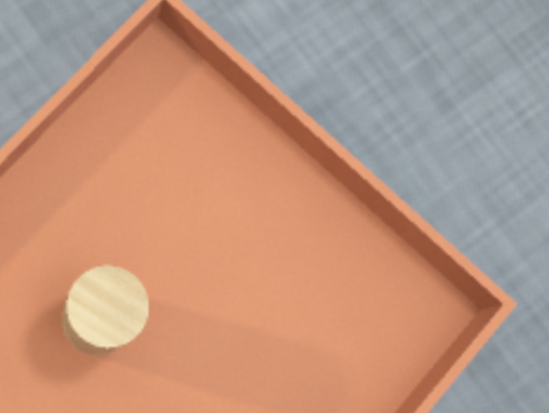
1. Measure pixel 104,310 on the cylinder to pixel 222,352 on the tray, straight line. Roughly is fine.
0.07 metres
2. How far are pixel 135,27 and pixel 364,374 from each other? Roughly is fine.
0.16 metres
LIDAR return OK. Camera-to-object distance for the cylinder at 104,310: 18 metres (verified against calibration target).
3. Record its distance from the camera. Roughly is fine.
It looks closer to 0.32 metres, so I'd double-check that 18 metres.
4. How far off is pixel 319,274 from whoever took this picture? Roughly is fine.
0.4 metres
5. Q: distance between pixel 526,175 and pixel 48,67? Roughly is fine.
0.21 metres
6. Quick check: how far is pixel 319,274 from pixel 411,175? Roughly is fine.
0.06 metres
